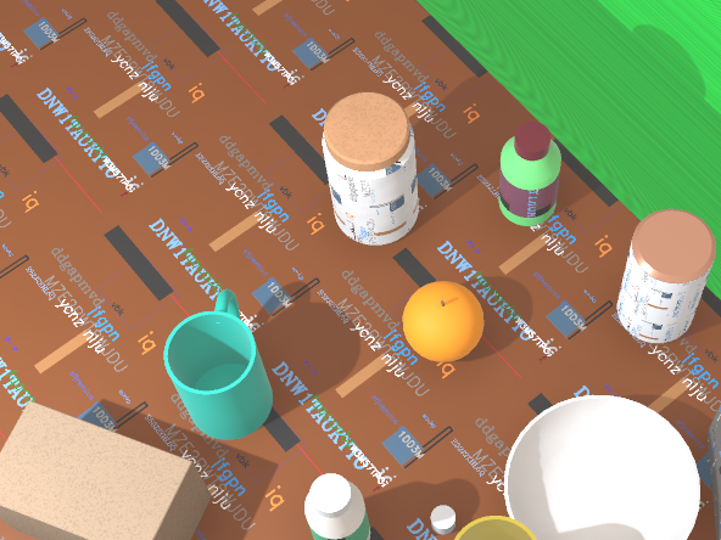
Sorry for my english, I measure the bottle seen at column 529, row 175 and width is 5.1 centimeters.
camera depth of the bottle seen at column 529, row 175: 119.5 centimeters
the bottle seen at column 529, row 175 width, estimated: 5.1 centimeters
